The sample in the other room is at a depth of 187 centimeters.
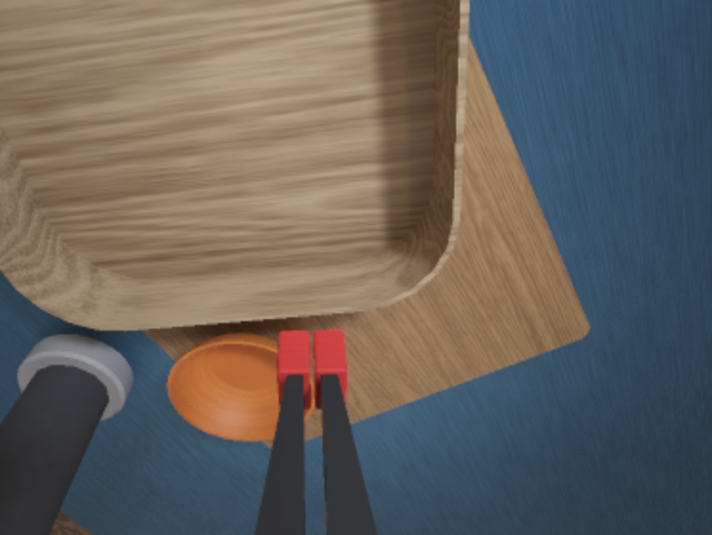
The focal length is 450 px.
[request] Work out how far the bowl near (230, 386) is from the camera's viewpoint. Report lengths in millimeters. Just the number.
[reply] 402
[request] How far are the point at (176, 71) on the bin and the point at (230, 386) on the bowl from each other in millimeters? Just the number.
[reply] 269
